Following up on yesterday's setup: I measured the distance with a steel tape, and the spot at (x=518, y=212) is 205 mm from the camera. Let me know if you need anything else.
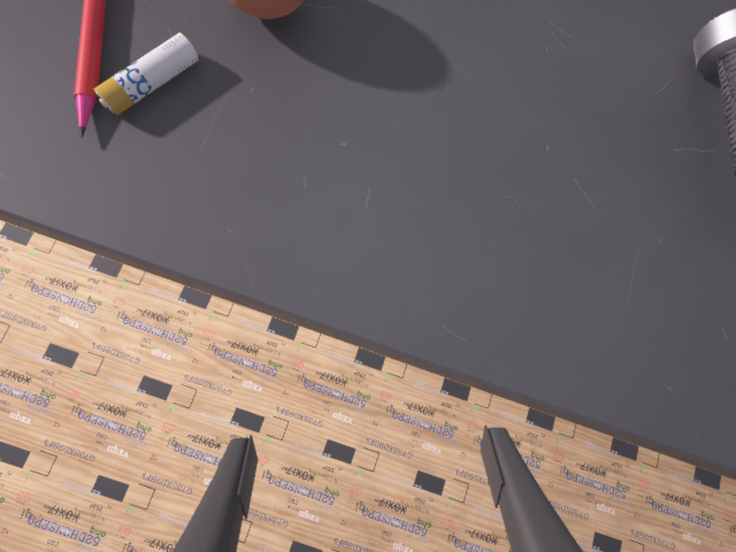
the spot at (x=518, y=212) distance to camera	205 mm
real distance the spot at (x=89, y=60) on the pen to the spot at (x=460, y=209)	165 mm
